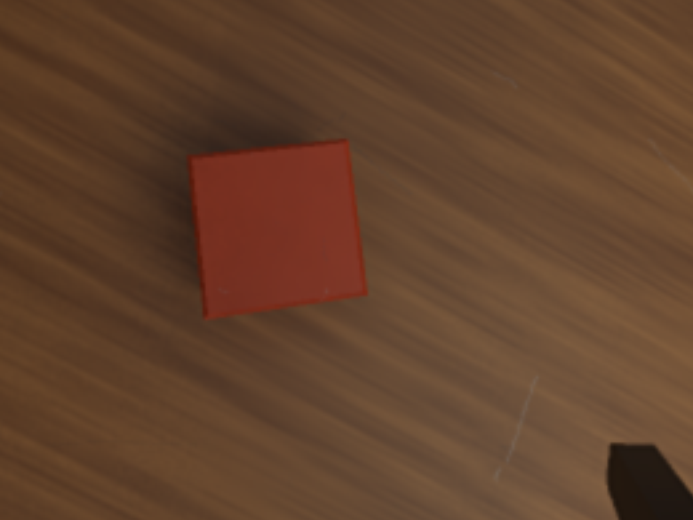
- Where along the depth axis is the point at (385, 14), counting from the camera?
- Approx. 23.4 cm
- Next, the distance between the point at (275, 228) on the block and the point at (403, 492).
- Approx. 10.3 cm
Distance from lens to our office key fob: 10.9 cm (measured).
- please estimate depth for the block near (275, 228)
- Approx. 18.9 cm
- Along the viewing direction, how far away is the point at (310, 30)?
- Approx. 23.1 cm
